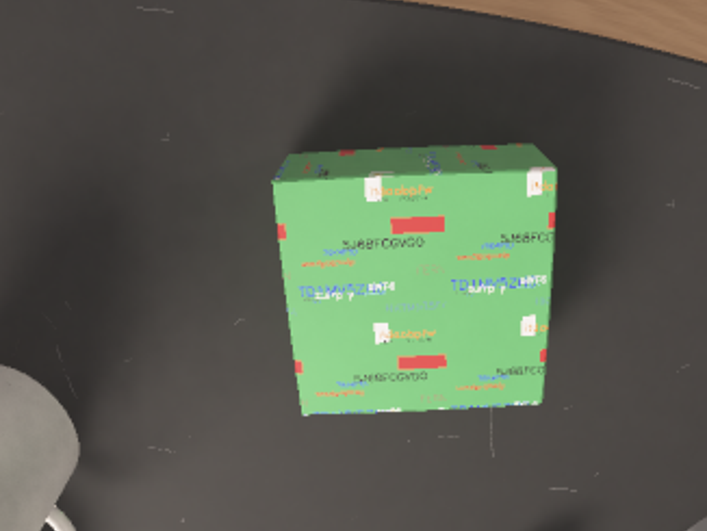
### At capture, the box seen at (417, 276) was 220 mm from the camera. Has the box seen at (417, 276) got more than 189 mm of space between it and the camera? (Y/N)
Y

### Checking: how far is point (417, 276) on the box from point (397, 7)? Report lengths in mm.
98

